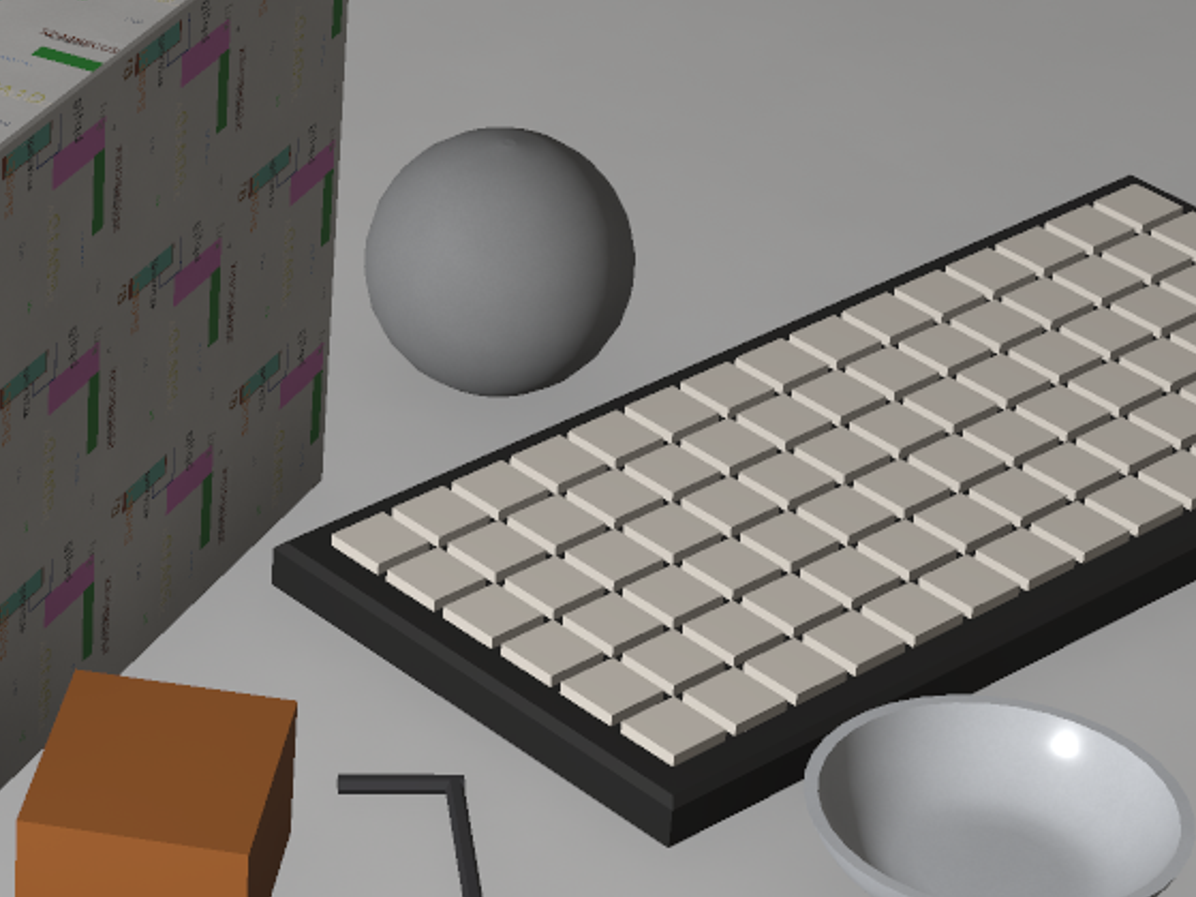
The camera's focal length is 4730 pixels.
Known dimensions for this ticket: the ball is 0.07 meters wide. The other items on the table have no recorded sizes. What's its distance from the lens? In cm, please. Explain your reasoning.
Actual span = 7.0 cm (your figure)
Edges: (379, 322), (618, 202)
Apparent span = sqrt((618 - 379)**2 + (322 - 202)**2) = 267 px
Distance = focal length * actual span / apparent span = 4730 * 7.0 / 267 = 124.0 cm
